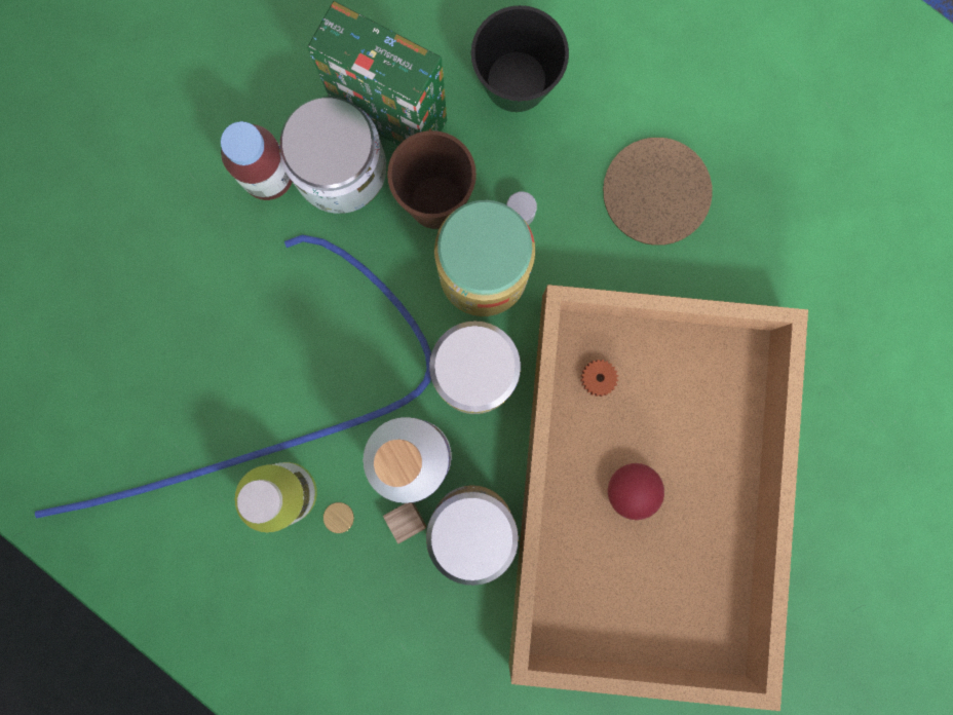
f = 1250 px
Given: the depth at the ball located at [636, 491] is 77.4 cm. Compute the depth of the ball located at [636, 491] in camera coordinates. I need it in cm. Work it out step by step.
Depth = 77.4 cm (as stated)
There's nothing to calculate: the depth is 77.4 cm.
